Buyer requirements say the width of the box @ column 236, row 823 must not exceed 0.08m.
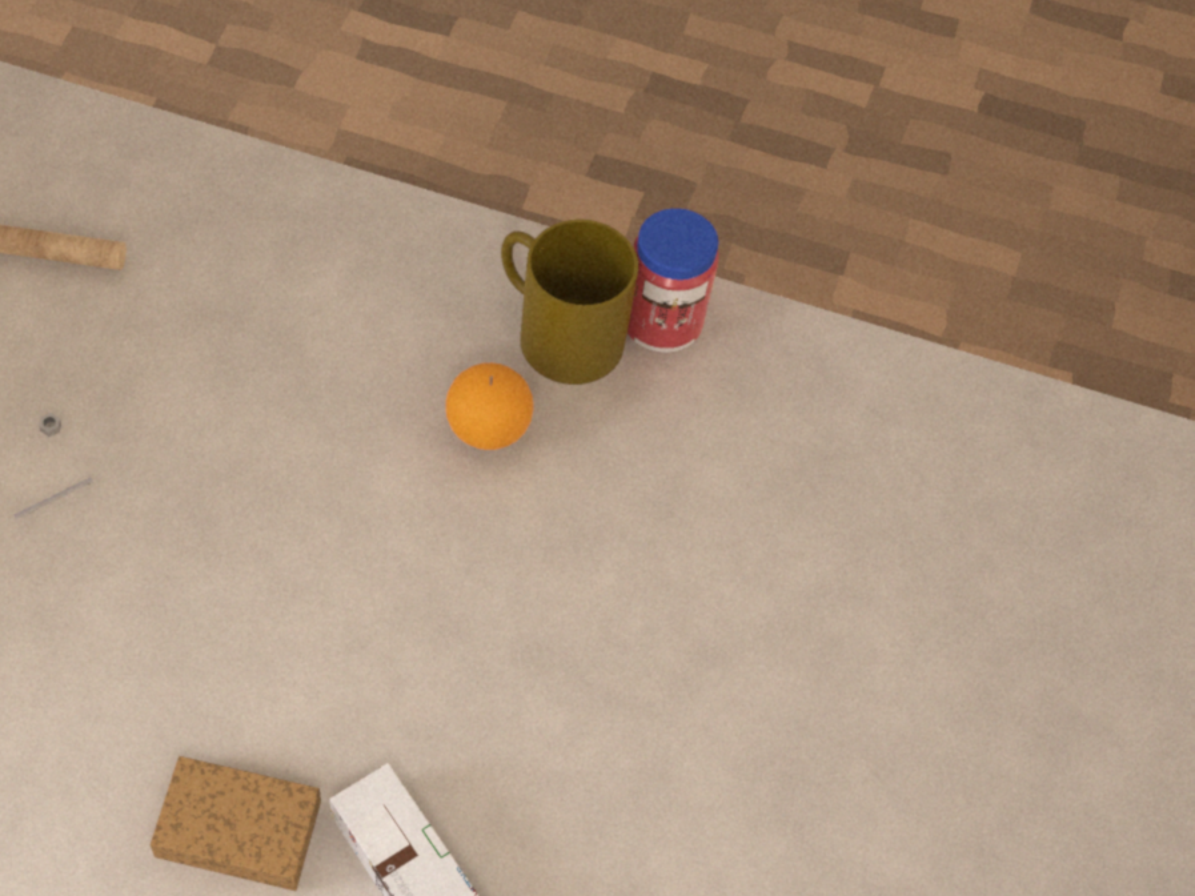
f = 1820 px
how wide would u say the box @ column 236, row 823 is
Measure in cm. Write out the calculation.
Distance ~ 129.9 cm
Edge pixels: (223, 872), (247, 771)
Apparent size = sqrt((247 - 223)**2 + (872 - 771)**2) = 104 px
Real size = distance * apparent size / focal length = 129.9 * 104 / 1820 = 7.4 cm
